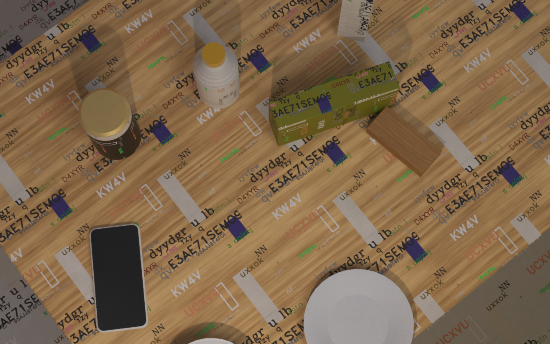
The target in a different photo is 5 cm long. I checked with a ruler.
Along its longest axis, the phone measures 14 cm.
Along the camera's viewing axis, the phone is 135 cm out.
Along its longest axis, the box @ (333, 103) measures 18 cm.
